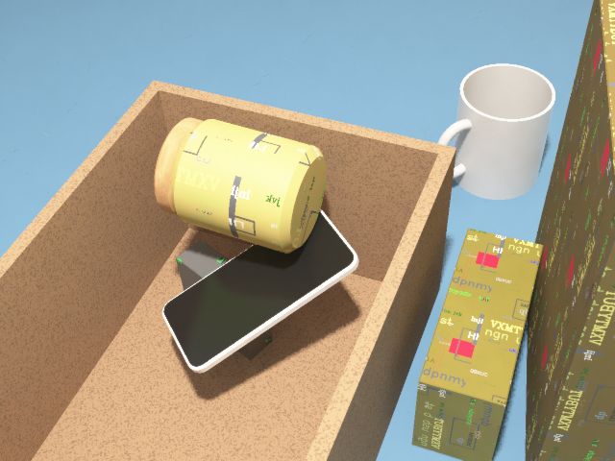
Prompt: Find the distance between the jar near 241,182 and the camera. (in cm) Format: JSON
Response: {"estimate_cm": 57.1}

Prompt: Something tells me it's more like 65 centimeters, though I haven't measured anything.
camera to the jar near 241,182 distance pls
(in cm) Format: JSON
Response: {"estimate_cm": 57.1}

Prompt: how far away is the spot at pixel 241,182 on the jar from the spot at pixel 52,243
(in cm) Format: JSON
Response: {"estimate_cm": 14.4}

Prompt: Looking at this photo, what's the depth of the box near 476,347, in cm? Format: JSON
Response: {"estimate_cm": 57.6}

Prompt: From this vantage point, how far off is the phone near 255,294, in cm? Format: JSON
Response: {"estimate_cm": 61.7}

